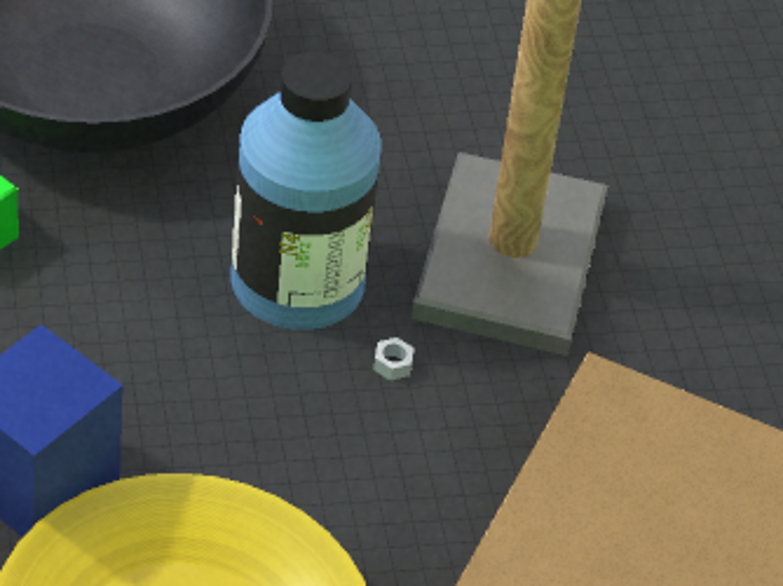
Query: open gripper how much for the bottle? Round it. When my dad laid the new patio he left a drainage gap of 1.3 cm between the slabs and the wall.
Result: 6 cm
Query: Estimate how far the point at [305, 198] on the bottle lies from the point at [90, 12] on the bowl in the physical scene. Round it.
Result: 24 cm
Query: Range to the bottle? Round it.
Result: 117 cm
